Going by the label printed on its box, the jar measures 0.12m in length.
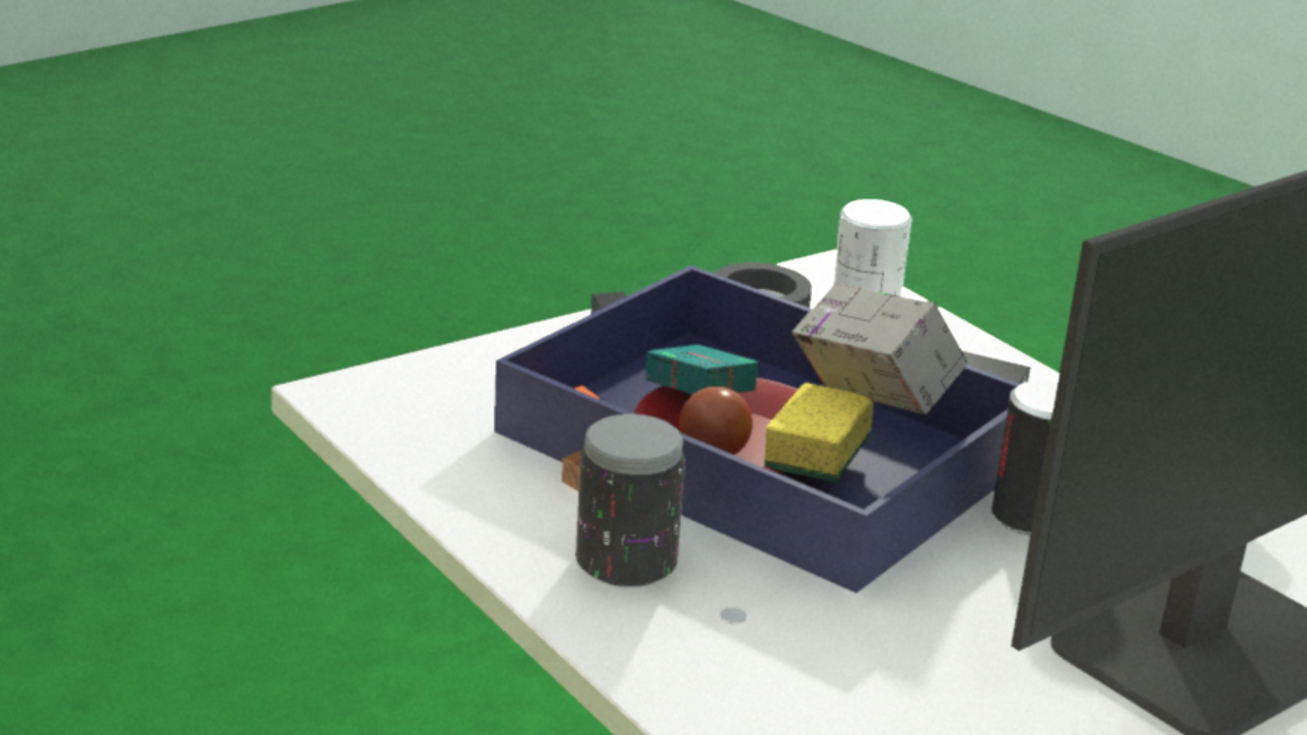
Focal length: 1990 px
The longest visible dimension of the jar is 0.12m.
